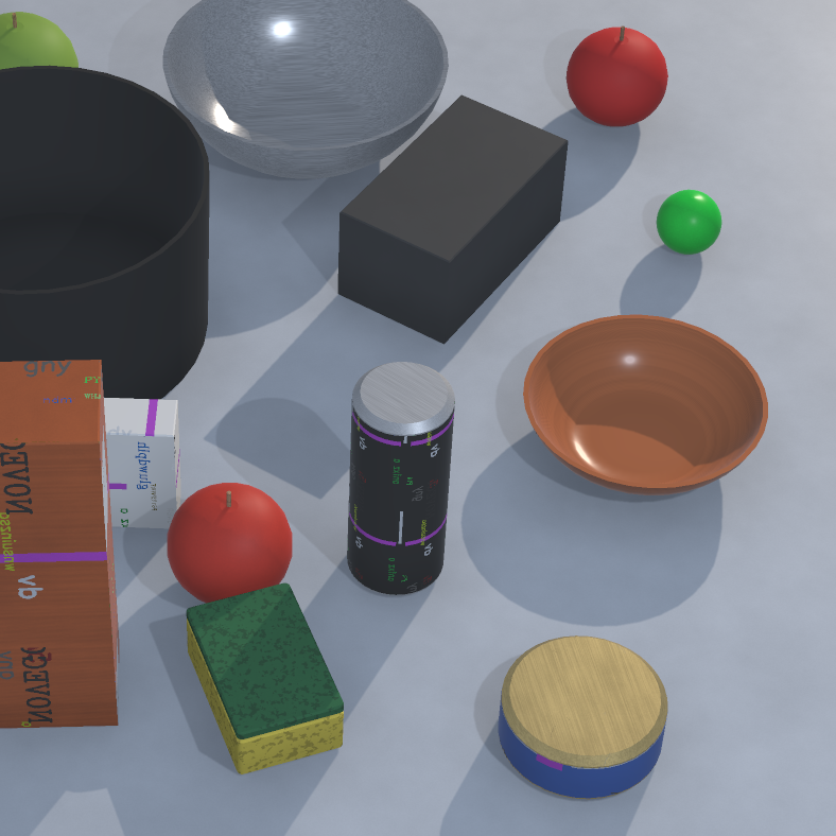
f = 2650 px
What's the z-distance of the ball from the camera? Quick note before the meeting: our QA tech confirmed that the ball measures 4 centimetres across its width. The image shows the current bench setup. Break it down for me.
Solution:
Physical size ~ 4.0 cm (your figure)
Edge pixels: (657, 222), (720, 222)
Apparent size = 720 - 657 = 63 px
Distance from the camera = focal length * physical size / apparent size = 2650 * 4.0 / 63 = 168.3 cm
